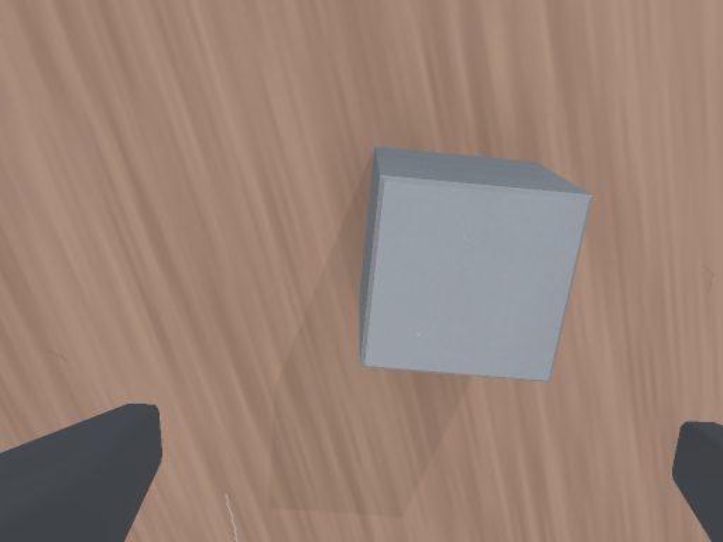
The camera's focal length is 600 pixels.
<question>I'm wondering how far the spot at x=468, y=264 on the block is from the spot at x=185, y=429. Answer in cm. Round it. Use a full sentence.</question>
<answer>The Euclidean distance from the spot at x=468, y=264 on the block to the spot at x=185, y=429 measures 11 cm.</answer>
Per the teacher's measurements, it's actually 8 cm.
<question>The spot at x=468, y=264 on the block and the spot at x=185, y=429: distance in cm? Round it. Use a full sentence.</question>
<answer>The vector from the spot at x=468, y=264 on the block to the spot at x=185, y=429 has a length of 8 cm.</answer>
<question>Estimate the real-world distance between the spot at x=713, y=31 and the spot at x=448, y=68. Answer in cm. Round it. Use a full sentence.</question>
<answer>From the spot at x=713, y=31 to the spot at x=448, y=68 it is 5 cm.</answer>
